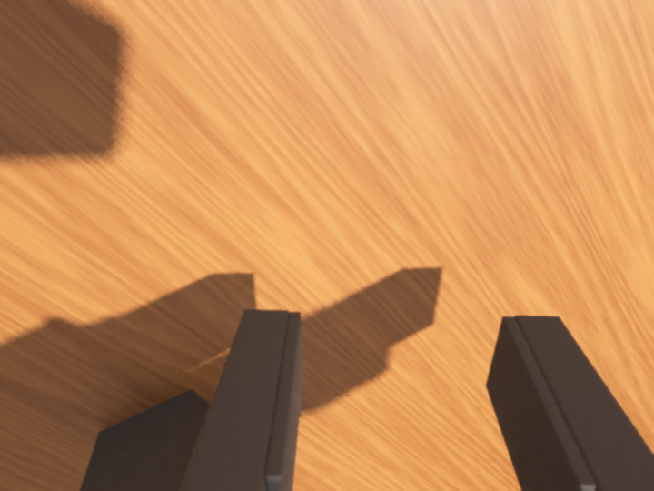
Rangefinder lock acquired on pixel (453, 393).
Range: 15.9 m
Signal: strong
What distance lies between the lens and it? That 15.9 m doesn't fit this picture. I'd estimate 15.9 cm.
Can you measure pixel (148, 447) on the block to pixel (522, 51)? 13.6 cm
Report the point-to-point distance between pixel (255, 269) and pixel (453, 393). 8.2 cm
